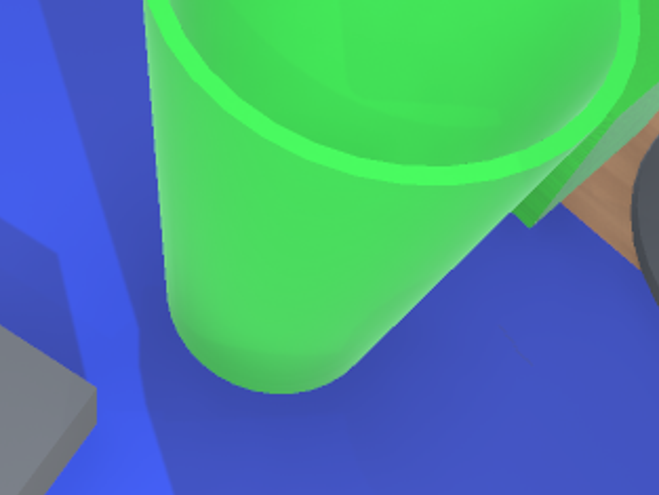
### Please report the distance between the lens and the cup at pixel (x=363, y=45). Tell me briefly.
The z-distance from the camera to the cup at pixel (x=363, y=45) is 21.8 cm.

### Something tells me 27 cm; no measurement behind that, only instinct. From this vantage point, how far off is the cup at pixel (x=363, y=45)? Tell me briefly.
The range from the camera to the cup at pixel (x=363, y=45) is 21.8 cm.

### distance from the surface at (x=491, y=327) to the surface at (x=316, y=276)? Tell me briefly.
A string stretched from the surface at (x=491, y=327) to the surface at (x=316, y=276) would measure 10.2 cm.

